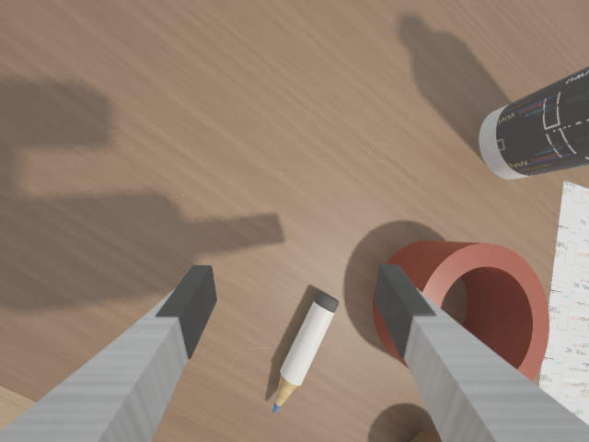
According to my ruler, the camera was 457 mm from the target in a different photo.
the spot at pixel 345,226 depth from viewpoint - 186 mm
